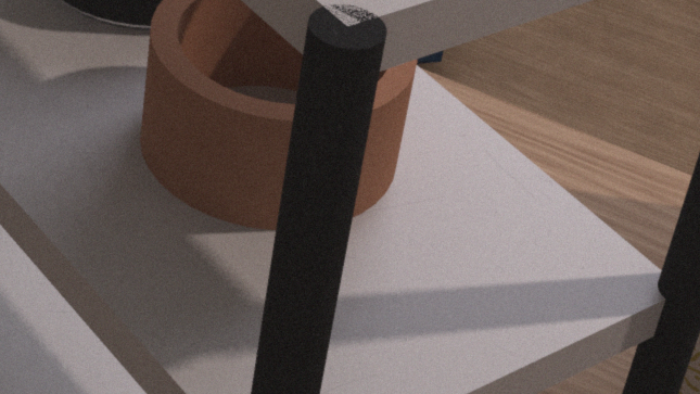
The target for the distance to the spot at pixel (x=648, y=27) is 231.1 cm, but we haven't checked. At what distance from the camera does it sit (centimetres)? About 286.9 cm.
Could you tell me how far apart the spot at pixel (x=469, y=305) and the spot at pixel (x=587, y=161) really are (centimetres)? The distance is about 40.1 cm.
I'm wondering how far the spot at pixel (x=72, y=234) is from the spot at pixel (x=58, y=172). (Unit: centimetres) ~3.4 cm
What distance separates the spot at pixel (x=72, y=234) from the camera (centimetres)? It's roughly 63.5 cm from the lens.
